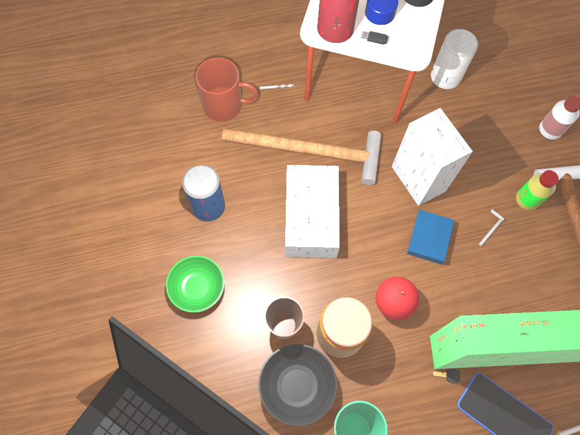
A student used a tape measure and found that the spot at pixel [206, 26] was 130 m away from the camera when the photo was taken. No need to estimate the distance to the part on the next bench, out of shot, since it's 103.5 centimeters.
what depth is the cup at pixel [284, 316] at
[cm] 104.8 centimeters.
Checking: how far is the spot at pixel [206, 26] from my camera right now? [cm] Roughly 128.3 centimeters. The 130 m figure must have the wrong number or unit.
